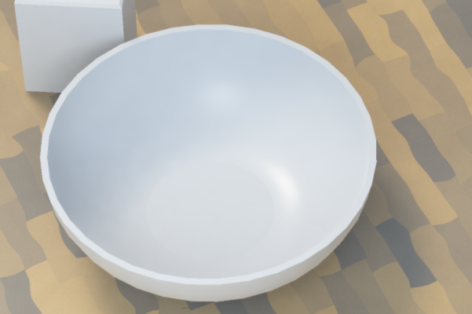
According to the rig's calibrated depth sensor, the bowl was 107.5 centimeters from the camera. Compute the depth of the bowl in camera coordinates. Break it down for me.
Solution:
Distance from the camera ≈ 107.5 cm (given)
There's nothing to calculate: the depth is 107.5 cm.
